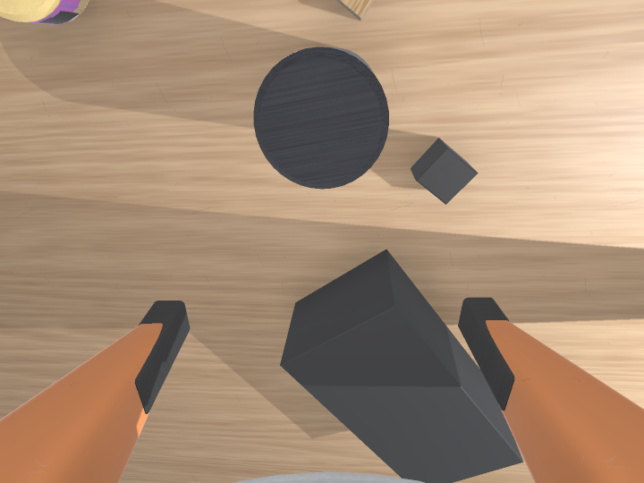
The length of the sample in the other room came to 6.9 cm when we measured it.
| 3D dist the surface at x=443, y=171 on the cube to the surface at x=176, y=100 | 21.8 cm. |
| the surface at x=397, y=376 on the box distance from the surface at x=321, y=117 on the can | 22 cm. |
